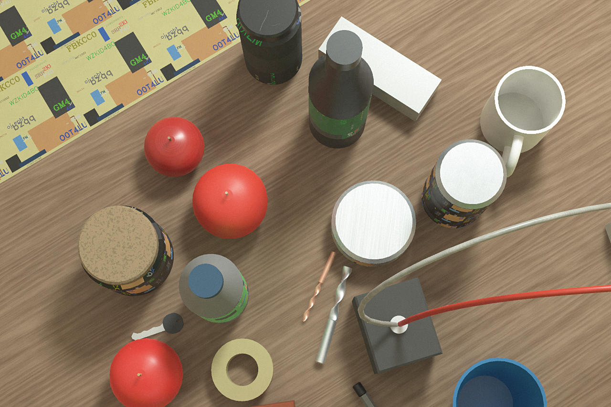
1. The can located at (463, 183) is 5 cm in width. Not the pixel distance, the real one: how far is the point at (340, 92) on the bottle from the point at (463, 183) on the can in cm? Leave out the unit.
11.4
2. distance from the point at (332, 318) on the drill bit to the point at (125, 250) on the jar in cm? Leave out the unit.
17.8
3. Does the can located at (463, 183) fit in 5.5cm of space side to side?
yes
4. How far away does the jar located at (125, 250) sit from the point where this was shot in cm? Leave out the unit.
72
